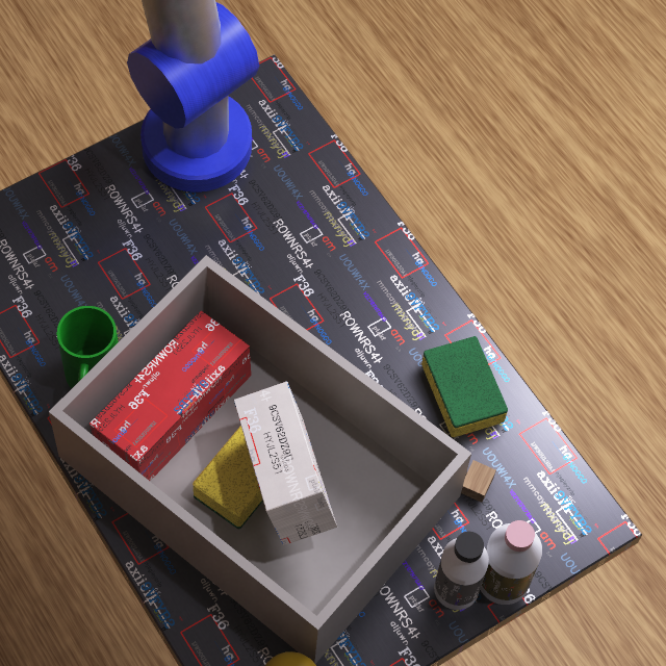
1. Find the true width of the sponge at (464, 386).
7 cm
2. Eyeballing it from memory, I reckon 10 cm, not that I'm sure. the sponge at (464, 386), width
7 cm
